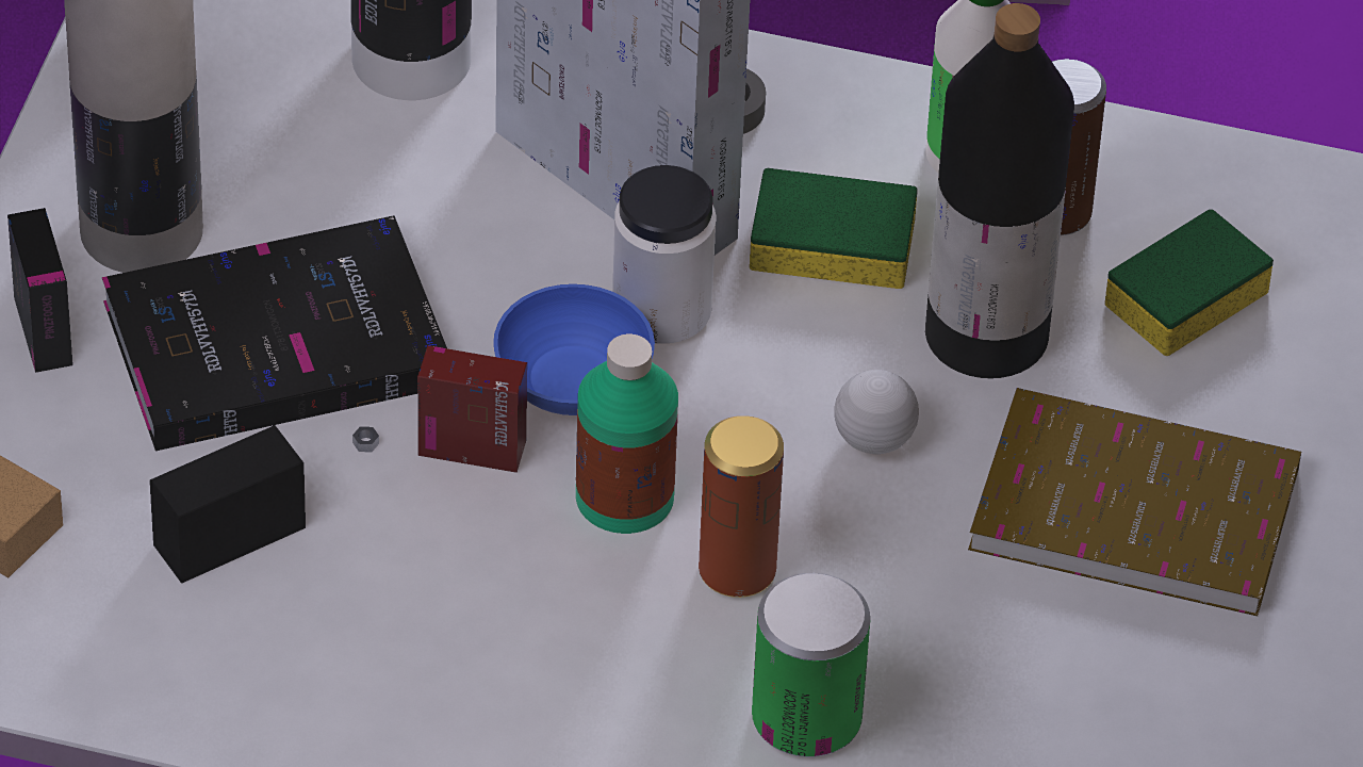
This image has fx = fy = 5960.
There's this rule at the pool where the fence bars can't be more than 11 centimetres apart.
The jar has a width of 7 centimetres.
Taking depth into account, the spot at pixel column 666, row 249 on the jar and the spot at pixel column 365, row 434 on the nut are 24 centimetres apart.
